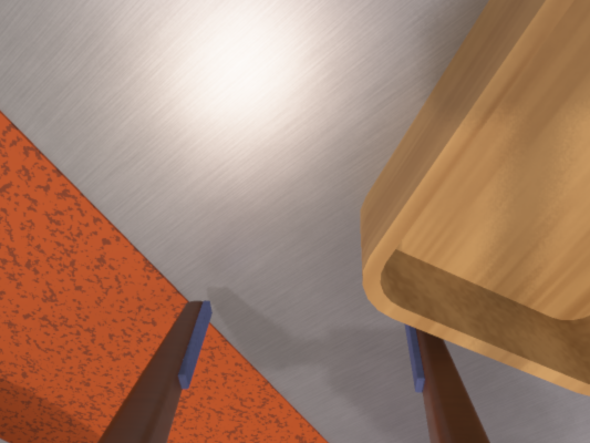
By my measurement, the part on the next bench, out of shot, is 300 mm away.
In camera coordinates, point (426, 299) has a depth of 136 mm.
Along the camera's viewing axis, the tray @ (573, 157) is 127 mm out.
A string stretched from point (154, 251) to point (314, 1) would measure 101 mm.
